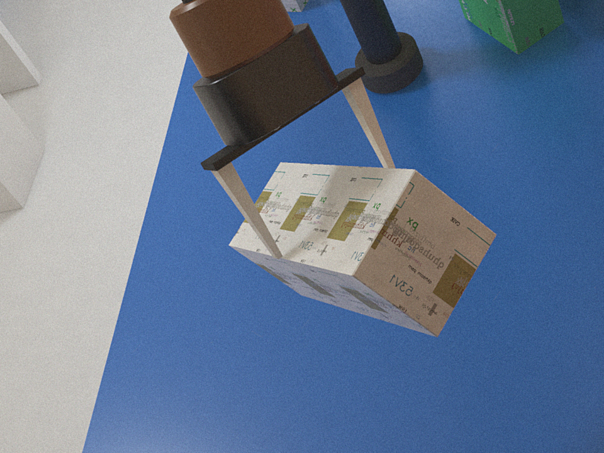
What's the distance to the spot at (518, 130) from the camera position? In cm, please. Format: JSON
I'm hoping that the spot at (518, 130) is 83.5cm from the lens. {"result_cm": 116.5}
